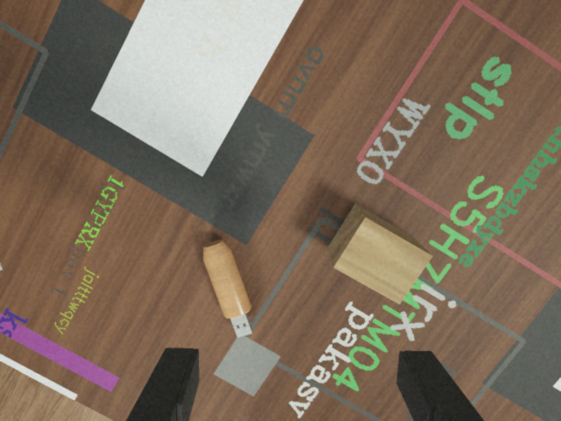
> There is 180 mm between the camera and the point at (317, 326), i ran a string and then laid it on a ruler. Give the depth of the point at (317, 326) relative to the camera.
180 mm from the camera.
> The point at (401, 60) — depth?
The depth is 156 mm.
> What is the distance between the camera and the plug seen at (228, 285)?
It's 166 mm away.
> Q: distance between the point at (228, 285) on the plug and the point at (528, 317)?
Straight line: 123 mm.
